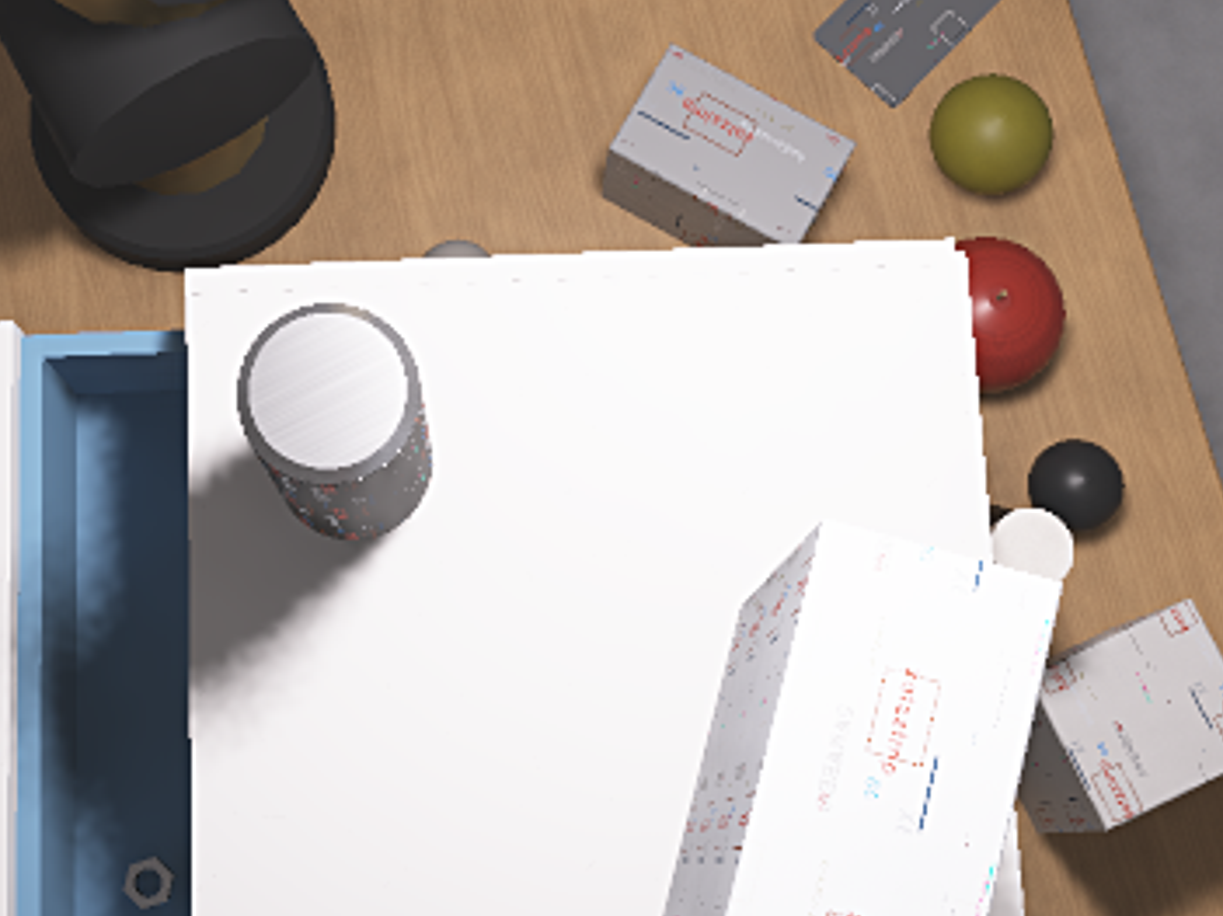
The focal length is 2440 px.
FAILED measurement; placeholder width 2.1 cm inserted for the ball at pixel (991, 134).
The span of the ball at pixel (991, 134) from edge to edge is 5.3 cm.
